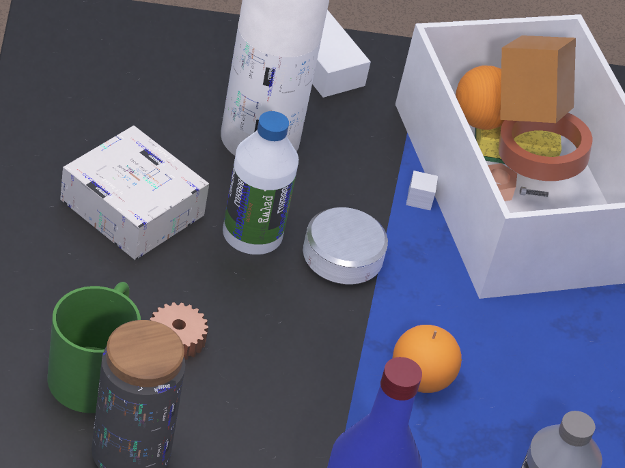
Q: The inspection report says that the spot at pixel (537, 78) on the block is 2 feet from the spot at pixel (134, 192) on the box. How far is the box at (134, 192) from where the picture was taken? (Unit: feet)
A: 8.6 feet
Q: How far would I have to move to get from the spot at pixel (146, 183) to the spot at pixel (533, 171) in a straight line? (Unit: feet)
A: 1.9 feet
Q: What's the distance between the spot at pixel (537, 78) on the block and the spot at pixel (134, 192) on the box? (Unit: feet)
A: 2 feet
